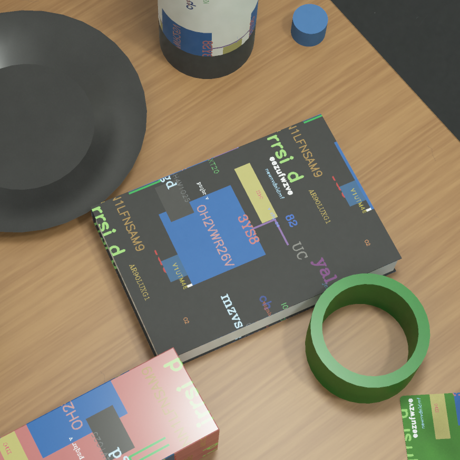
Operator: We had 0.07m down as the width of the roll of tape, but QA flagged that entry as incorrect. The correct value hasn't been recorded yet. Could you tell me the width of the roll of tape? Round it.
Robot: 0.09m
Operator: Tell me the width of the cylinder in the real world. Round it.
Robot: 0.03m
